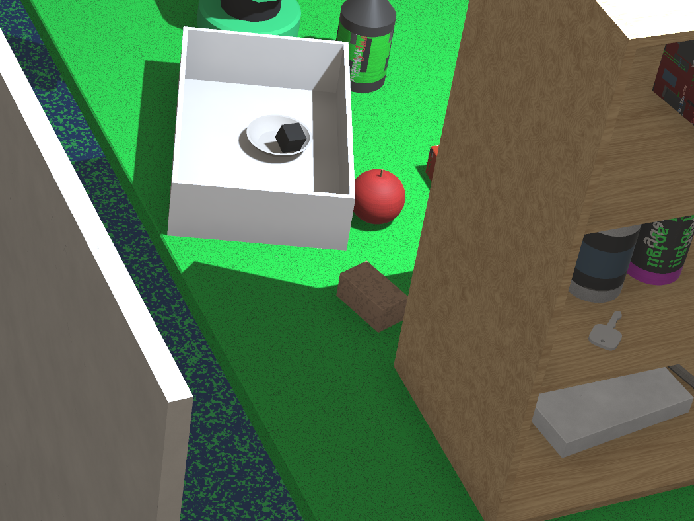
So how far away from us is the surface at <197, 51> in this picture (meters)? About 2.2 metres from the camera.
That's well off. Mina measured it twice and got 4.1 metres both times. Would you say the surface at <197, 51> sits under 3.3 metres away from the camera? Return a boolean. false
